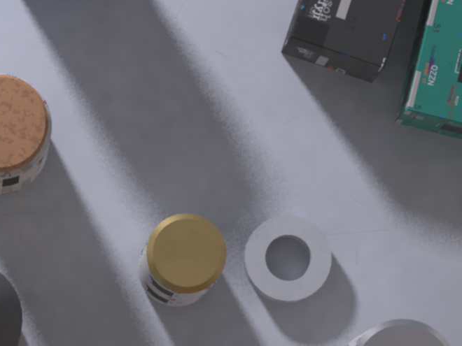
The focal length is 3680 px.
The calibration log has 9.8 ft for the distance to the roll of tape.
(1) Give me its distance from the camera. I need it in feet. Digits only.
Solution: 9.8
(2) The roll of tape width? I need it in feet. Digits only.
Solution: 0.2
